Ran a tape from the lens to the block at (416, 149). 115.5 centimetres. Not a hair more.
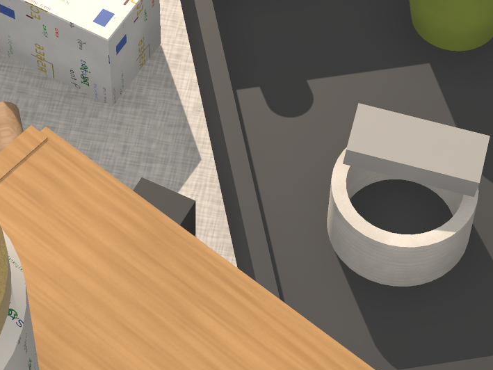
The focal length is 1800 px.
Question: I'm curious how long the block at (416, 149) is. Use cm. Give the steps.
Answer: Depth = 115.5 cm (as stated)
Endpoints: (351, 133), (483, 166)
Size in the image = √((483 - 351)² + (166 - 133)²) = 136 px
True size = depth · size in the image / focal length = 115.5 · 136 / 1800 = 8.7 cm
